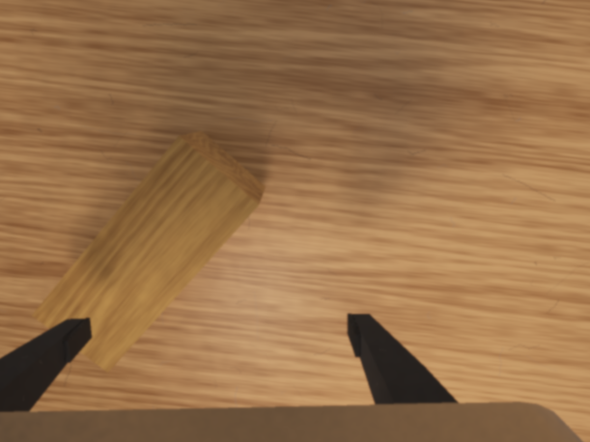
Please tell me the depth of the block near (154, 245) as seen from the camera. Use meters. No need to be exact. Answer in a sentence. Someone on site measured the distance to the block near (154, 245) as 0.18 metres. That's given as 0.18 metres.
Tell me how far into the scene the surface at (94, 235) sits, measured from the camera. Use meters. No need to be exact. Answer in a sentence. The camera is 0.22 metres from the surface at (94, 235).
